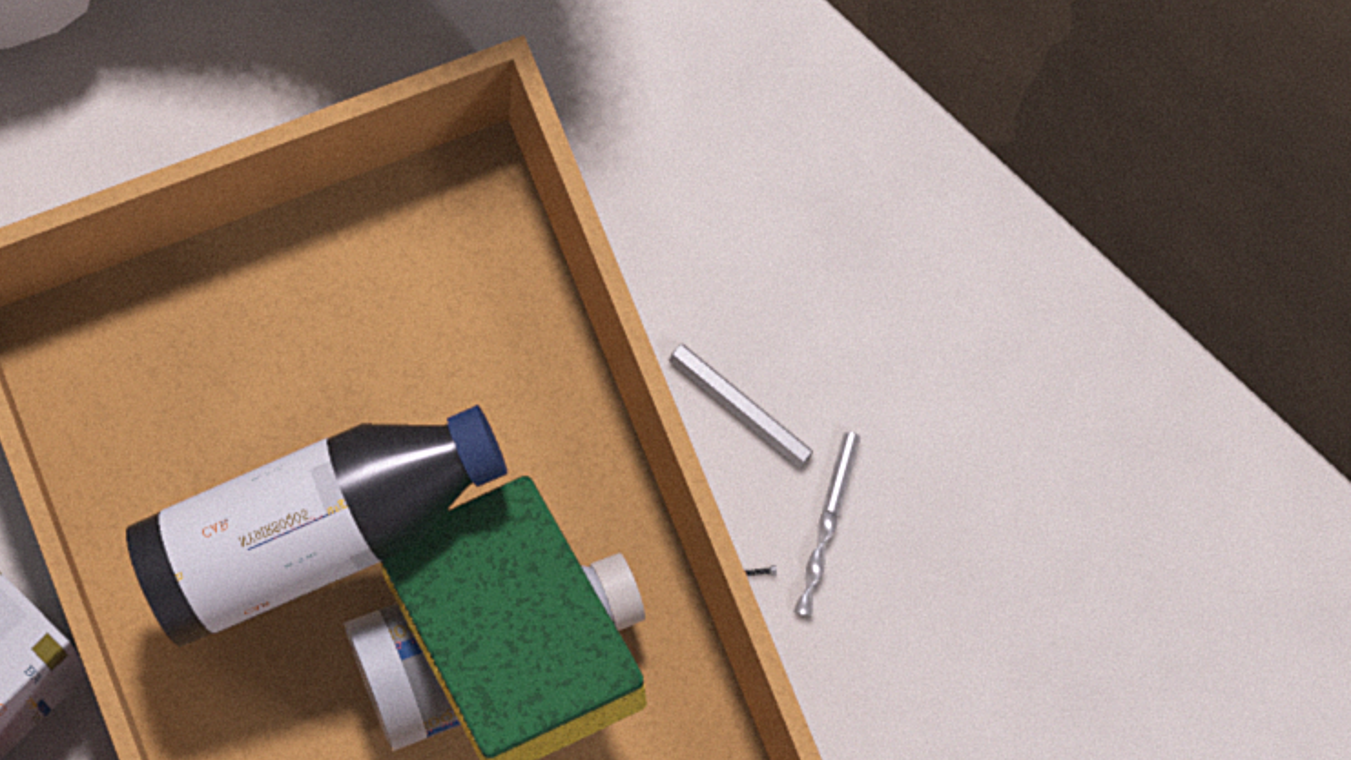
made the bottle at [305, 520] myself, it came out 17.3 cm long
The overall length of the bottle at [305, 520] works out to 17.3 cm.
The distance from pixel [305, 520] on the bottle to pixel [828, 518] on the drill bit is 28.3 cm.
